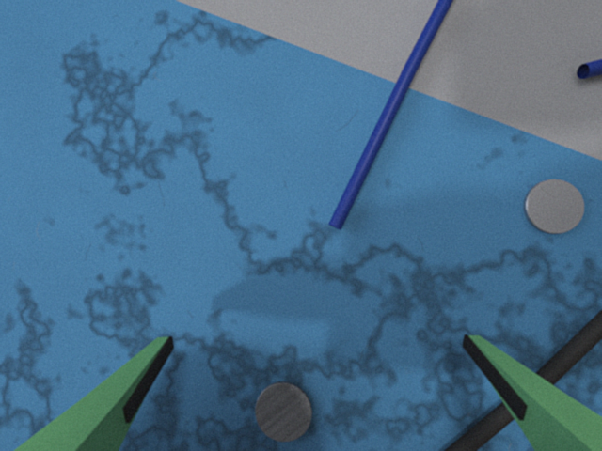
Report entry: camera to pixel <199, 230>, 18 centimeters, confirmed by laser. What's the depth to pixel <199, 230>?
18 centimeters.

